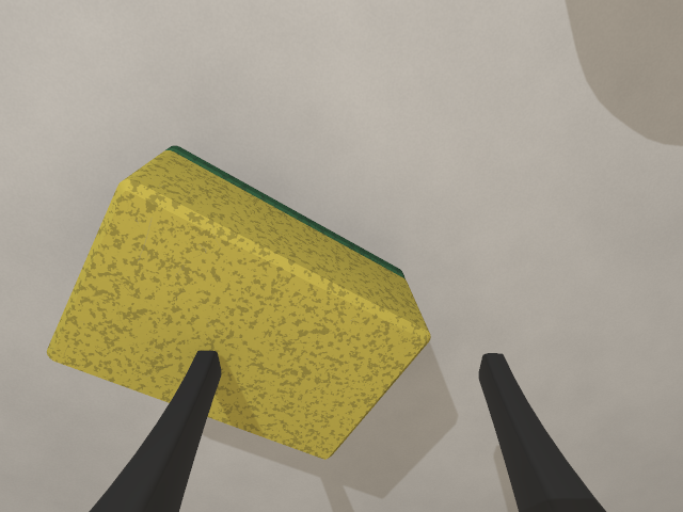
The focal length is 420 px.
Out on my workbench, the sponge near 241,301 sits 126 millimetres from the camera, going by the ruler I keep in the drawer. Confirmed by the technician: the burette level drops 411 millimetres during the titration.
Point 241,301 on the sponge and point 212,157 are 59 millimetres apart.
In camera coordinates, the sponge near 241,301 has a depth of 126 millimetres.
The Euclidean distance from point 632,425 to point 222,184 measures 254 millimetres.
